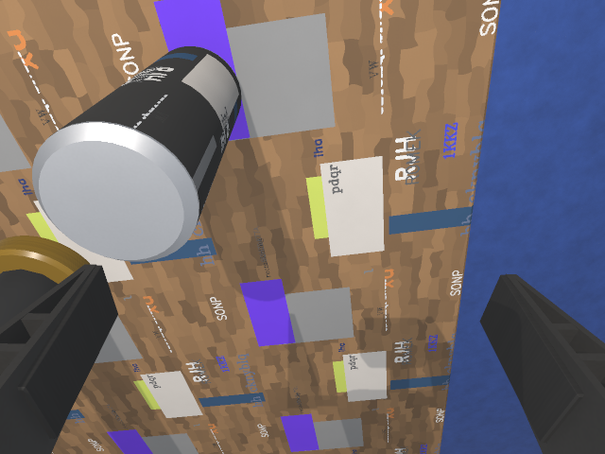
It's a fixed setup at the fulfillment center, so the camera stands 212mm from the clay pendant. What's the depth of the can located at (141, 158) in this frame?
116mm.
